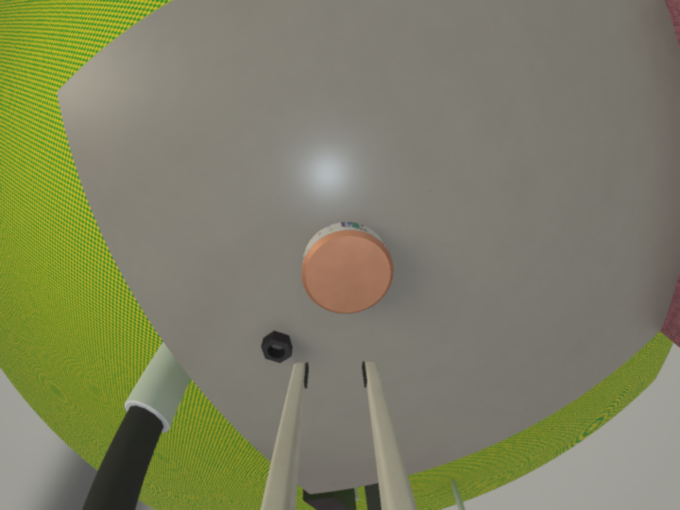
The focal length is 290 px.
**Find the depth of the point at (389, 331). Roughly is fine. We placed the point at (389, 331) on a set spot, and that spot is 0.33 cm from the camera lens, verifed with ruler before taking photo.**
About 0.33 metres, going by the photo. Is 0.33 cm a typo?

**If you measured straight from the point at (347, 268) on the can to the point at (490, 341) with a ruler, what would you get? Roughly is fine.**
Approximately 0.25 metres

